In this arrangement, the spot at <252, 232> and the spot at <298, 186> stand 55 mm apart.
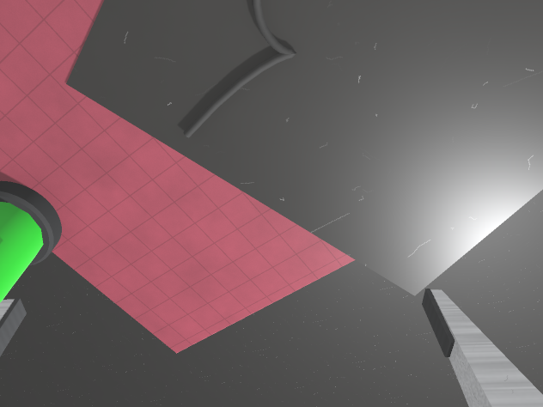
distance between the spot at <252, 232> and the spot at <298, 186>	55 mm.
